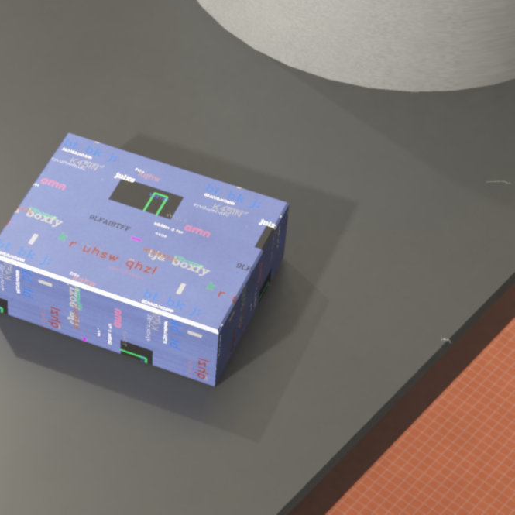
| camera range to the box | 68.1 centimetres |
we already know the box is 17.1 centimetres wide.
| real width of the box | 17.1 centimetres |
